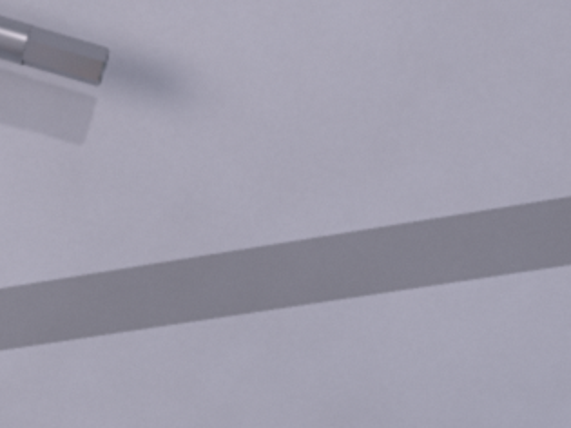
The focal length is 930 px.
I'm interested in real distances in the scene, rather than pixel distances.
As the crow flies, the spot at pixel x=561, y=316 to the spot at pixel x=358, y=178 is 3.8 cm.
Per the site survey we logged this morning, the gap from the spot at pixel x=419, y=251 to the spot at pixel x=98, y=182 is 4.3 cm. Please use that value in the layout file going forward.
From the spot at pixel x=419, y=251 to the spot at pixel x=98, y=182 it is 4.3 cm.
